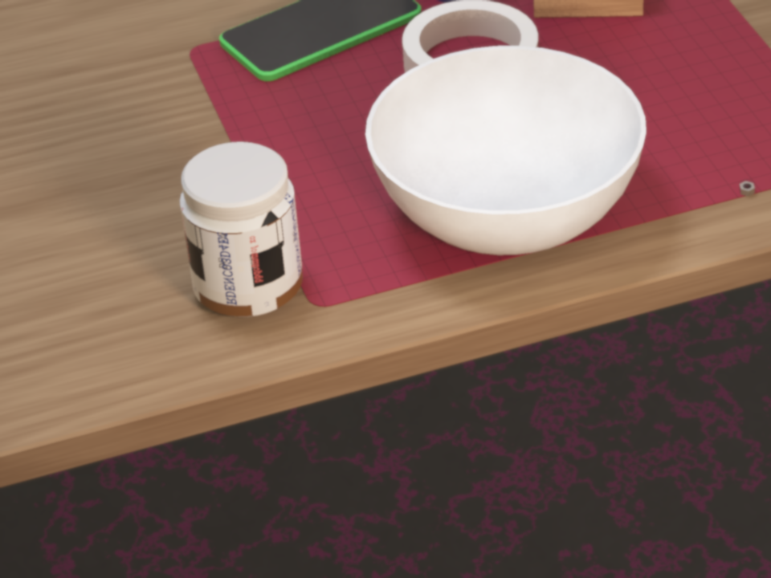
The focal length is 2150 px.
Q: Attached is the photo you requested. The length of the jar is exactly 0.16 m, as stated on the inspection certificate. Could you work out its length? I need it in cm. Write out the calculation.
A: Physical size ≈ 16.0 cm (from the question)
There's nothing to calculate: the length is 16.0 cm.
